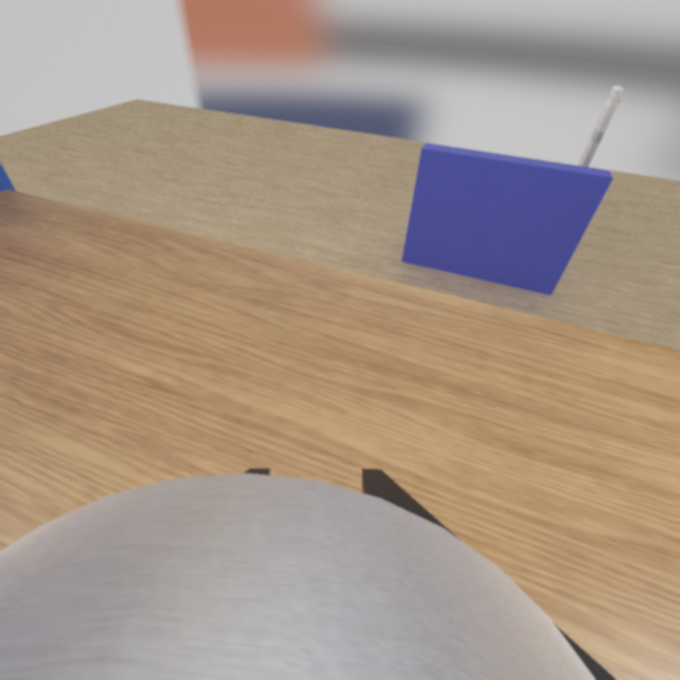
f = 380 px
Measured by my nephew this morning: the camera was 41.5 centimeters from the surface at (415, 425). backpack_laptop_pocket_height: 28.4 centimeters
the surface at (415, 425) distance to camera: 41.5 centimeters.
